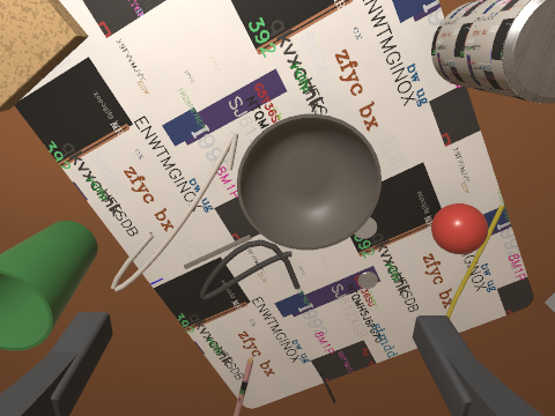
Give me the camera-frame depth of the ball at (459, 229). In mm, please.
354 millimeters.
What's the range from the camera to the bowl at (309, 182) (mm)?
380 millimeters.
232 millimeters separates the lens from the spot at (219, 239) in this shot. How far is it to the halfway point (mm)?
116 millimeters.
